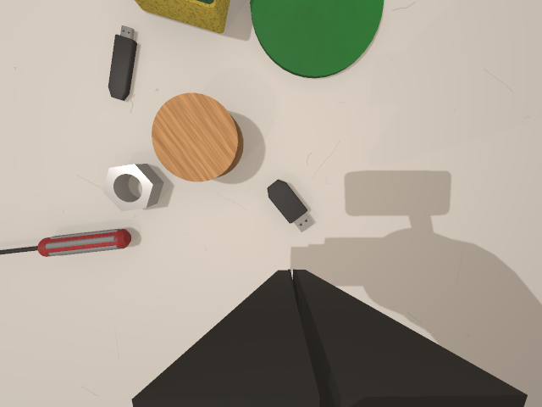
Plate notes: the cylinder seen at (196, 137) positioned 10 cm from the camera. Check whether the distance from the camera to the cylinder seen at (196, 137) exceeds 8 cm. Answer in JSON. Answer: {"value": true}
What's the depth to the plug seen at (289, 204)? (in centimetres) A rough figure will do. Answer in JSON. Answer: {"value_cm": 12}
